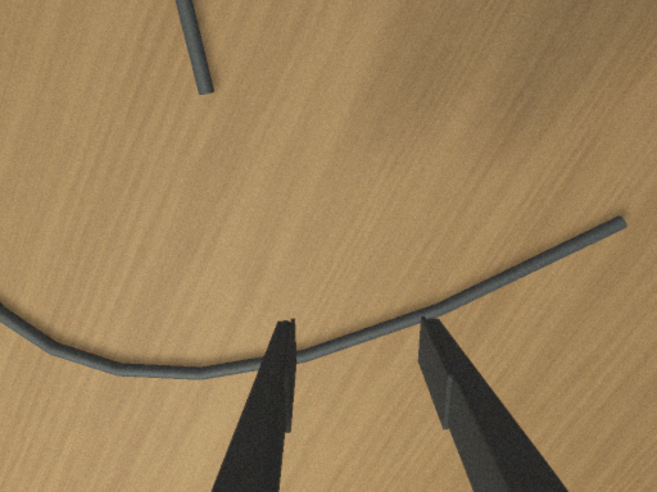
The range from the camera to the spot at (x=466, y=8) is 167 millimeters.
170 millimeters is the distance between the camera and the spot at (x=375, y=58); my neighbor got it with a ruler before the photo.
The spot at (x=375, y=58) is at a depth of 170 millimeters.
